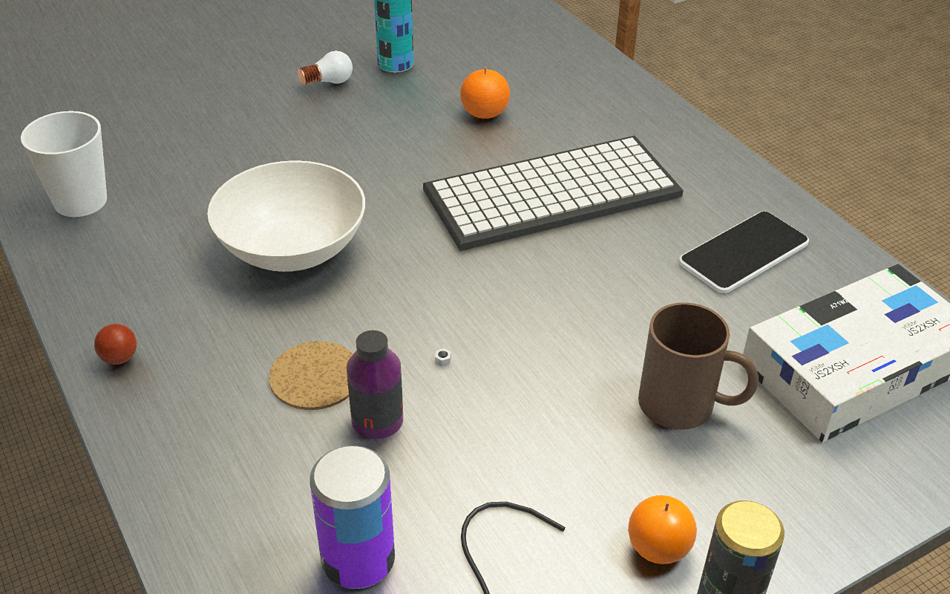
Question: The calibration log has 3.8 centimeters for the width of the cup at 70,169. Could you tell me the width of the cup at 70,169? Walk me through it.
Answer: Physical span = 3.8 cm (as stated)
No estimate is needed, so the answer is 3.8 cm.
